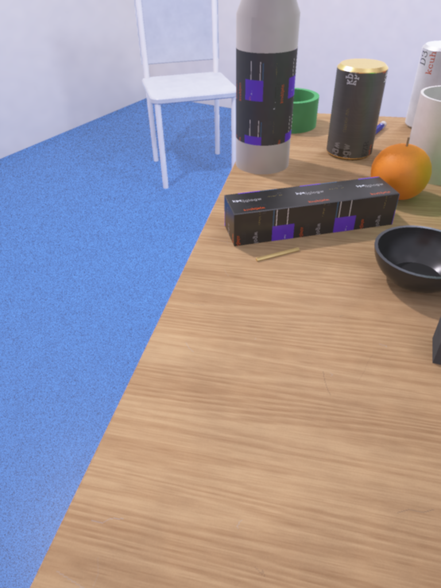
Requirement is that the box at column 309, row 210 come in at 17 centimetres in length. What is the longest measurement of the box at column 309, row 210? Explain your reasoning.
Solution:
Distance from the camera ~ 49.3 cm
Edges: (224, 221), (398, 199)
Size in the image = sqrt((398 - 224)**2 + (221 - 199)**2) = 175 px
Focal length ~ 450 px
Real size = distance from the camera * size in the image / focal length = 49.3 * 175 / 450 = 19.2 cm
